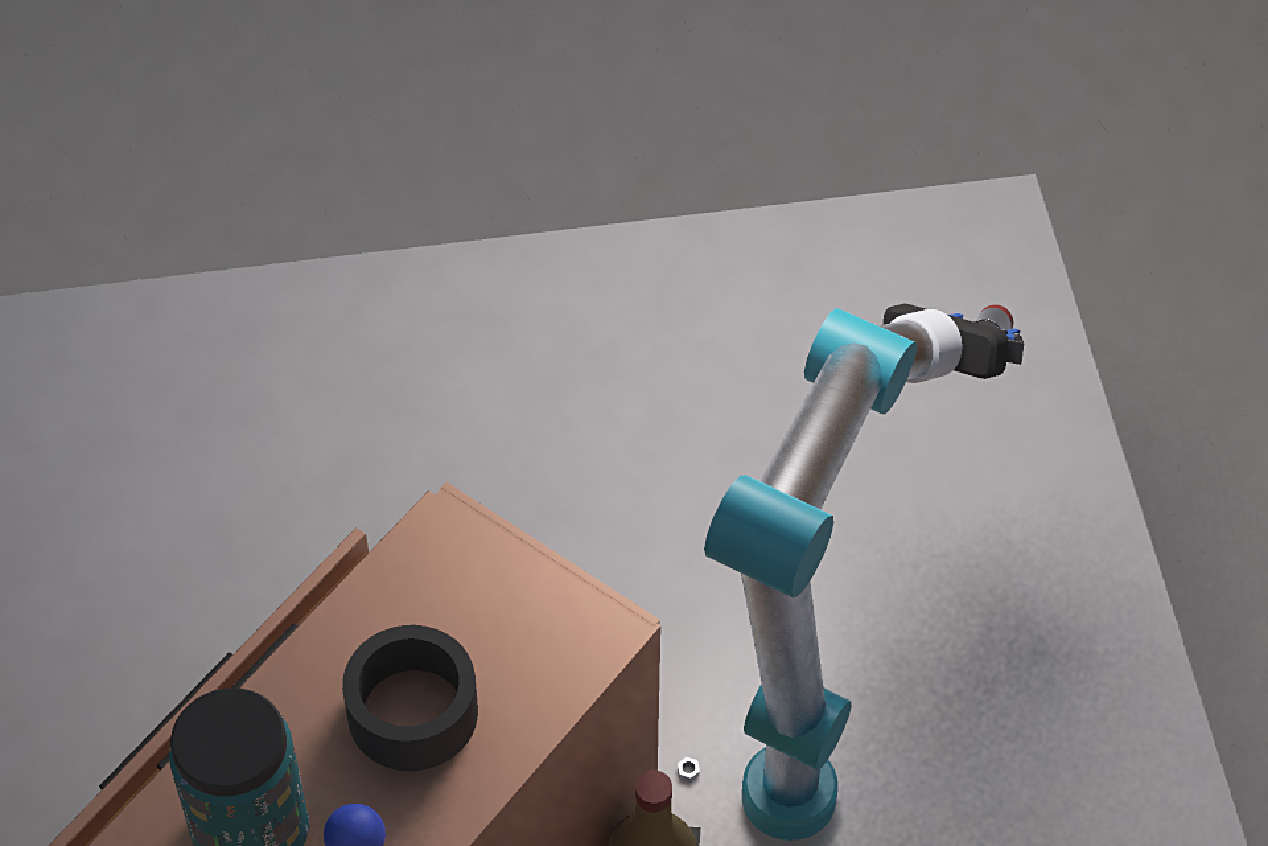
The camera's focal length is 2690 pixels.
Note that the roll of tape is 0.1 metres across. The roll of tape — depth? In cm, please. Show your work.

Real size = 10.0 cm (your figure)
Endpoints: (345, 704), (475, 691)
Size in pixels = sqrt((475 - 345)^2 + (704 - 691)^2) = 131 px
Depth = focal length * real size / size in pixels = 2690 * 10.0 / 131 = 205.3 cm
